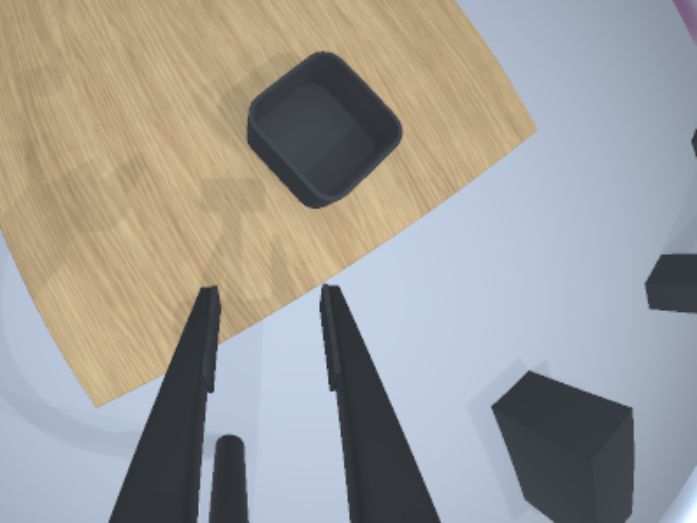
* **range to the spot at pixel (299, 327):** 42 in
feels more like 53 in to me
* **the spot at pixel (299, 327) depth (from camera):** 42 in
